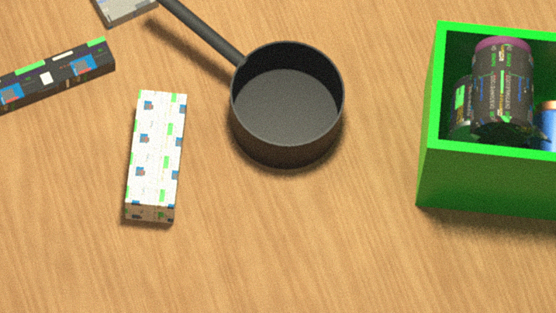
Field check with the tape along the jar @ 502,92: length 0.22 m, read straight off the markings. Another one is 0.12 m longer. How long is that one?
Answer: 0.34 m
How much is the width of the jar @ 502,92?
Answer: 0.12 m
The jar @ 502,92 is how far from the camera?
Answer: 5.79 m
